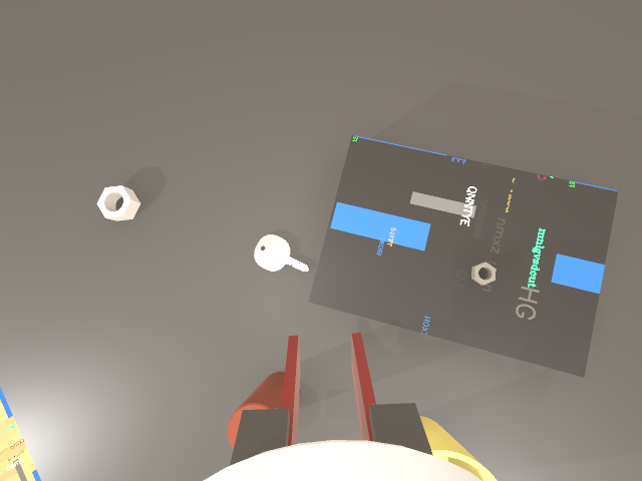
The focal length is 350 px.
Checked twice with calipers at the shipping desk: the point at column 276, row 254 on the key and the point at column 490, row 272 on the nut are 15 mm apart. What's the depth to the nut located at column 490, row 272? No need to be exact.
23 cm

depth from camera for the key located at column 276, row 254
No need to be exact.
28 cm

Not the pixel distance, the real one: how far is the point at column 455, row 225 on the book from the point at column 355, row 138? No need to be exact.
9 cm

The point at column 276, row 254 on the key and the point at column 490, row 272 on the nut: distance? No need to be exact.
It looks closer to 15 cm, so I'd double-check that 15 mm.

